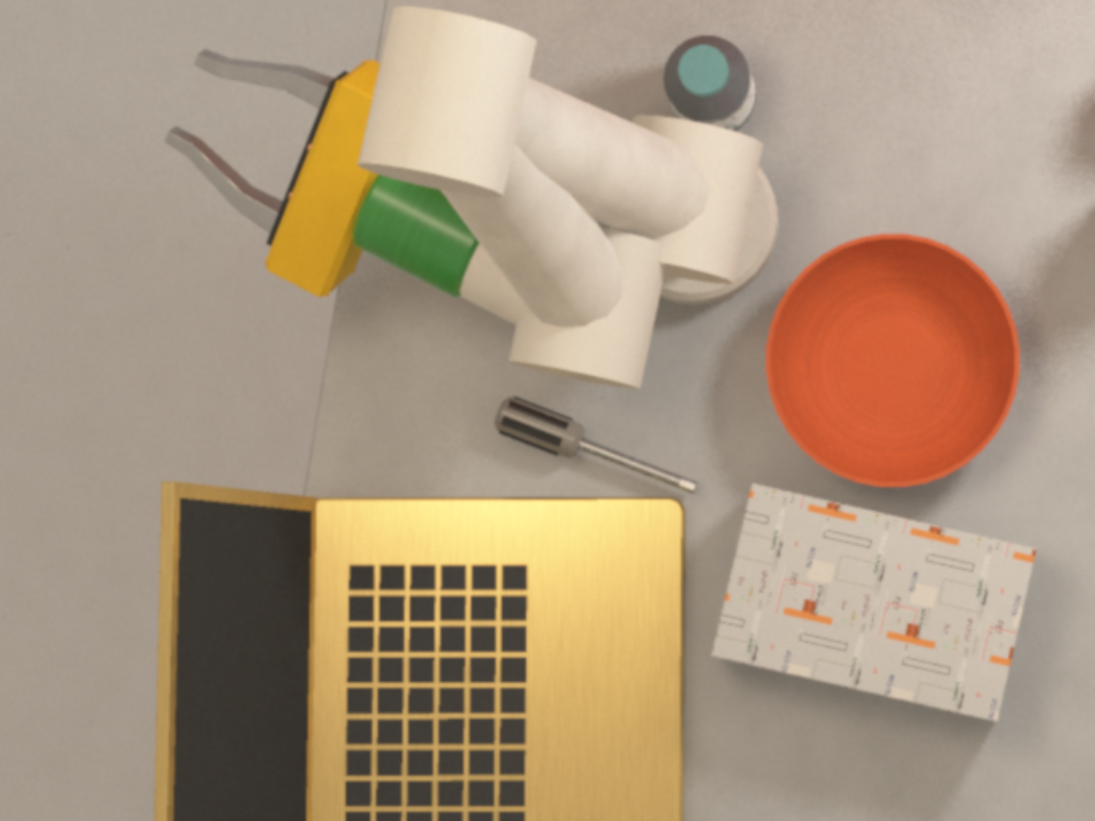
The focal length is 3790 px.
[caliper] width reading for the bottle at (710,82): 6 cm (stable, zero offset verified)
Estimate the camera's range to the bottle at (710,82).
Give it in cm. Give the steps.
Real size = 6.0 cm (as stated)
Edges: (666, 69), (755, 90)
Size in pixels = √((755 − 666)² + (90 − 69)²) = 91 px
Distance from the camera = focal length × real size / size in pixels = 3790 × 6.0 / 91 = 249.9 cm
